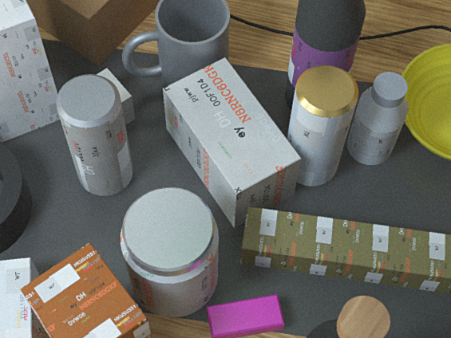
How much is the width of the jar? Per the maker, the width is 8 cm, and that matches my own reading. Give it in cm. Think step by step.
Physical span = 8.0 cm, as given
There's nothing to calculate: the width is 8.0 cm.
